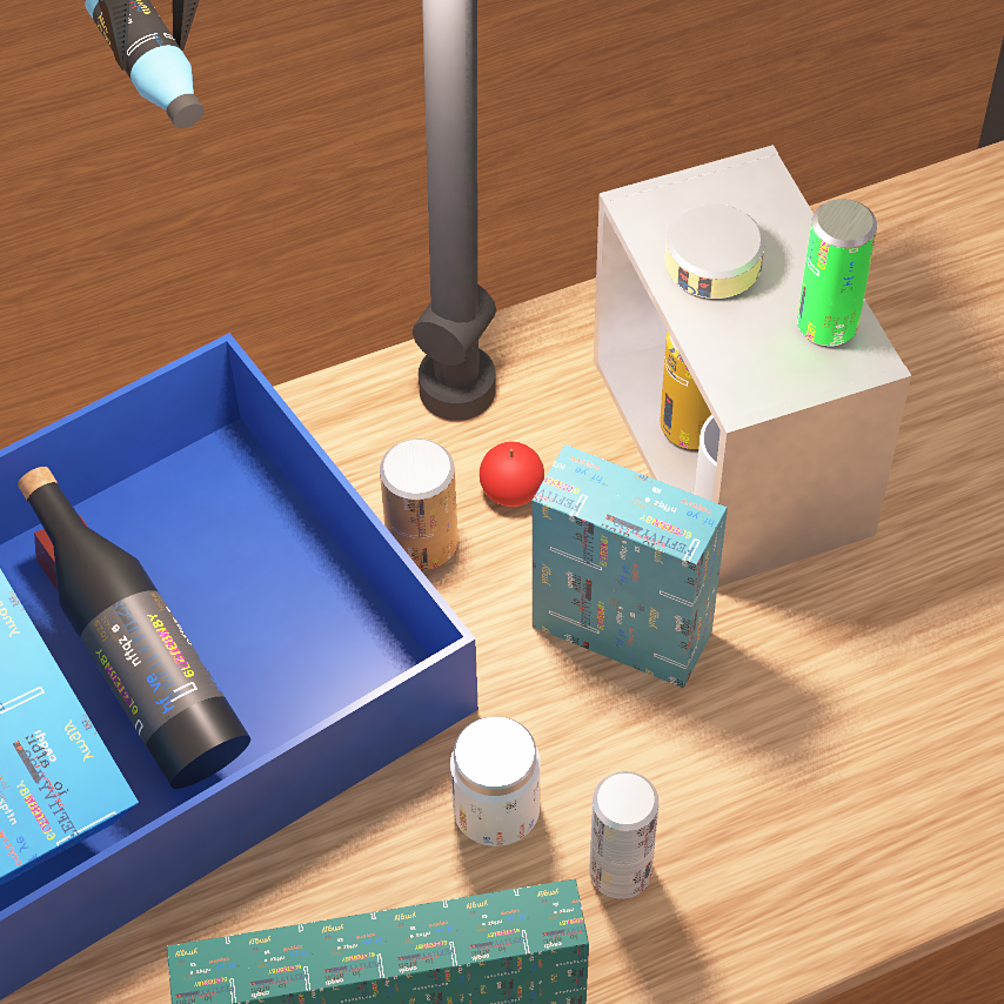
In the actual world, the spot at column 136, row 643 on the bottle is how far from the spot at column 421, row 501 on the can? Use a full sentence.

The distance from the spot at column 136, row 643 on the bottle to the spot at column 421, row 501 on the can is 0.28 meters.

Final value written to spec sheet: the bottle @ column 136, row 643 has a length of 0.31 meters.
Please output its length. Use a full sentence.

The overall length of the bottle @ column 136, row 643 works out to 0.31 meters.

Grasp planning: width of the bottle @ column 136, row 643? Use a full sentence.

The width across the bottle @ column 136, row 643 works out to 0.07 meters.

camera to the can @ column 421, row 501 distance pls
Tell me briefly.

The can @ column 421, row 501 sits 1.98 meters from the camera.

